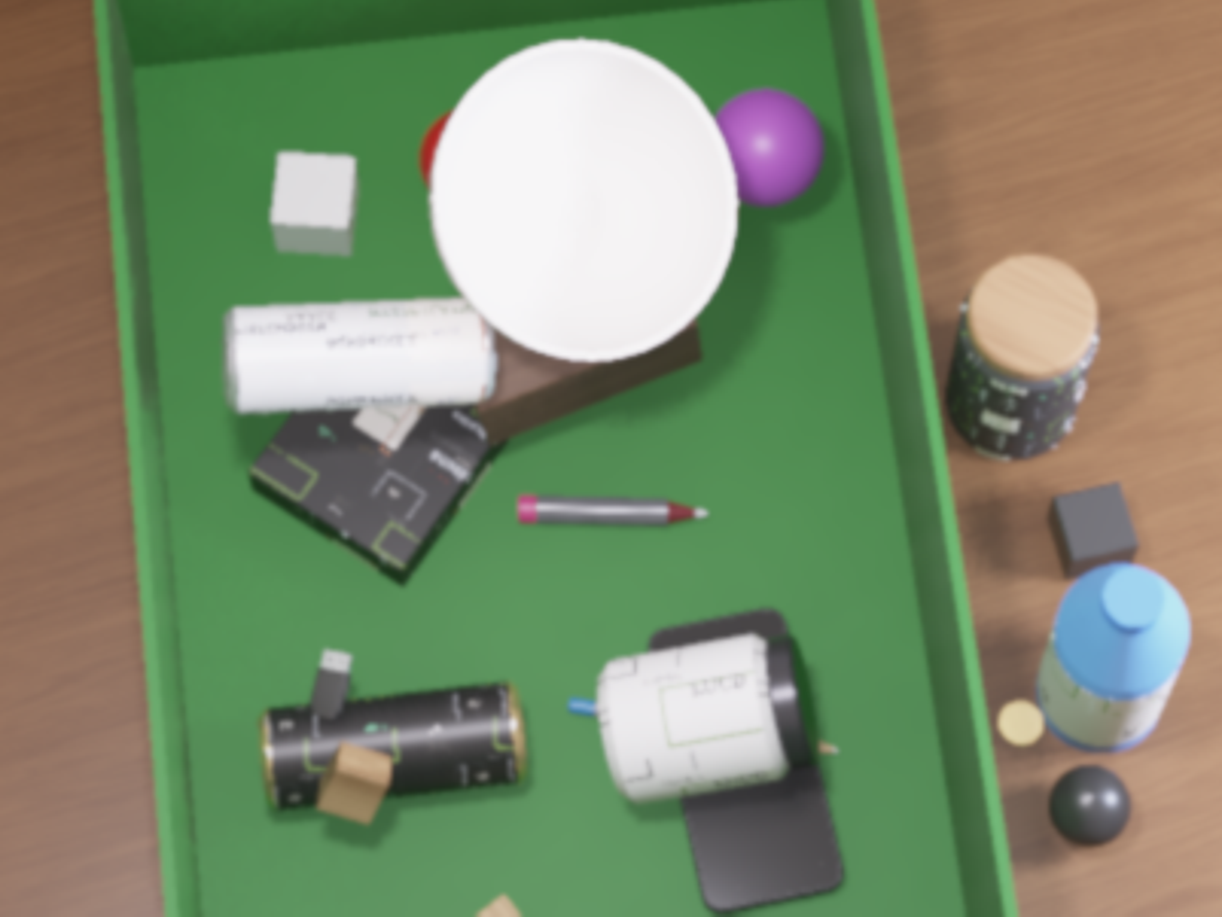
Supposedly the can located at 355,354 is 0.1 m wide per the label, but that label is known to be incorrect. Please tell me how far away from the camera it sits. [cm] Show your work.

True size ≈ 5.1 cm
Endpoints: (355, 306), (360, 406)
Apparent size = sqrt((360 - 355)^2 + (406 - 306)^2) = 100 px
Focal length ≈ 4250 px
Depth = focal length * true size / apparent size = 4250 * 5.1 / 100 = 216.8 cm
